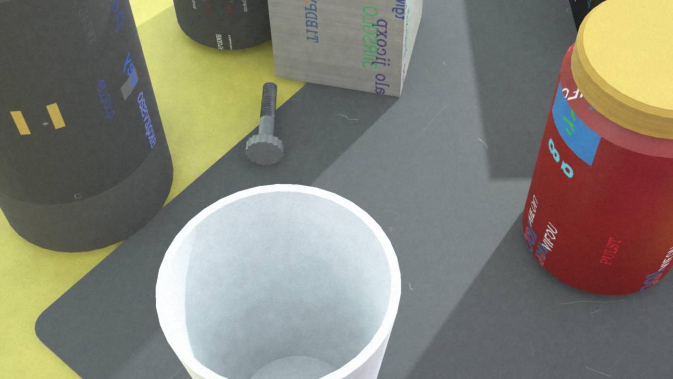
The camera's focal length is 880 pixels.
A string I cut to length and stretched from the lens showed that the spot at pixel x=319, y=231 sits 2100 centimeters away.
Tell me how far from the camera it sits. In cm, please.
Roughly 32.3 centimeters. The 2100 centimeters figure must have the wrong number or unit.

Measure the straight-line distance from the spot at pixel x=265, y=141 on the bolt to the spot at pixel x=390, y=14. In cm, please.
8.9 centimeters

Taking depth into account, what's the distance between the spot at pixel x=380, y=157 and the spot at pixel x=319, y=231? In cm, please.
14.3 centimeters

